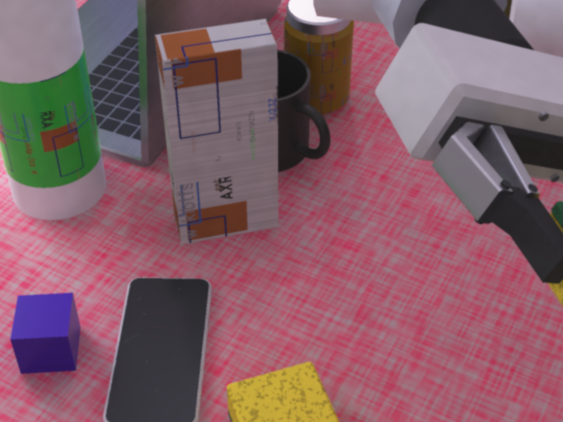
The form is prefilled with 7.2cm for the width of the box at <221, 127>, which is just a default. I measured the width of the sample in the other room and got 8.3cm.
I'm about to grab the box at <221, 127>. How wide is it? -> 9.1cm
